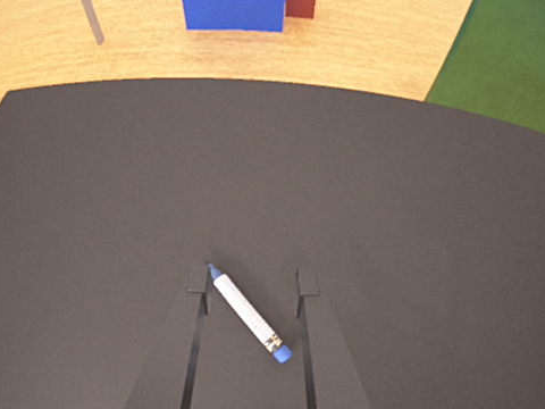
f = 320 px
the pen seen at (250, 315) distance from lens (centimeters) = 21
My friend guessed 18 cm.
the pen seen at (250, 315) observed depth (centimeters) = 21
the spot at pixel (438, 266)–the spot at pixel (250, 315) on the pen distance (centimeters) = 17
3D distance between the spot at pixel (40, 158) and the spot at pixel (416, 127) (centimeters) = 41
